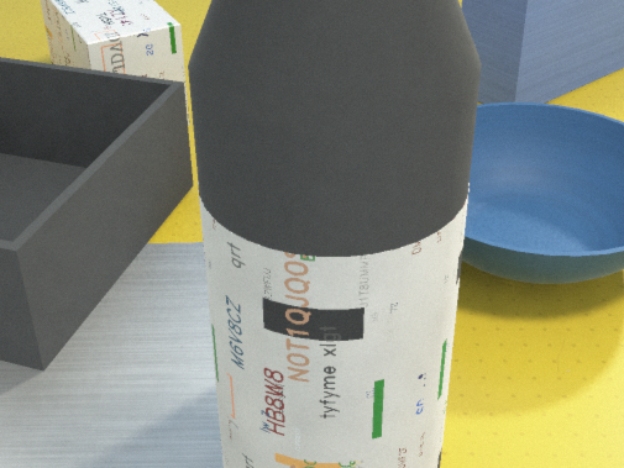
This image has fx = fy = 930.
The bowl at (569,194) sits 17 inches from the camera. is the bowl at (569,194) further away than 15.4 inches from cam yes
